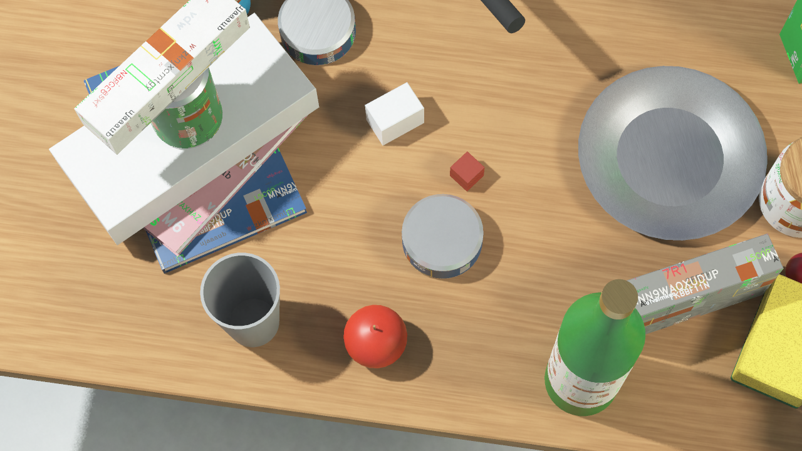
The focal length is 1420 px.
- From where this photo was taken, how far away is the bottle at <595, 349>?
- 4.1 feet
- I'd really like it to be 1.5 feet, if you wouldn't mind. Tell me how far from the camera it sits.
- 4.1 feet
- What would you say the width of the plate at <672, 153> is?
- 0.7 feet
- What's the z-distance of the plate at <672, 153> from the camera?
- 5 feet
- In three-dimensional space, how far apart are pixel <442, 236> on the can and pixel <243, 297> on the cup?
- 0.7 feet
